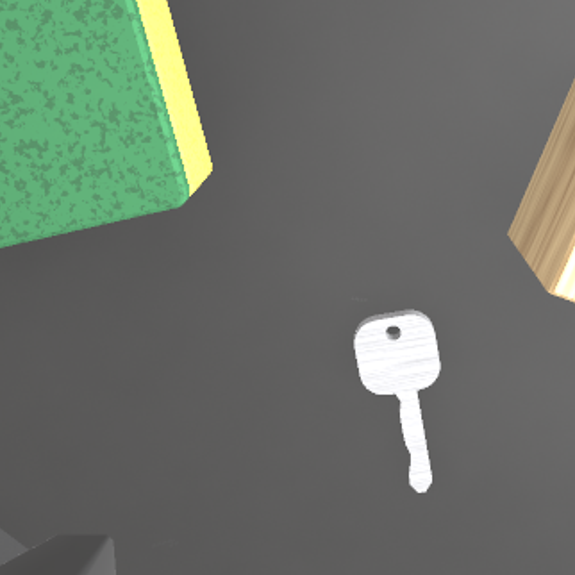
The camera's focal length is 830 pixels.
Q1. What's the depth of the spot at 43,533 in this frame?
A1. 9.6 inches, roughly.

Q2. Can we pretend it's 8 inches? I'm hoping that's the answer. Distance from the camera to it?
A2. Somewhere near 9.6 inches.

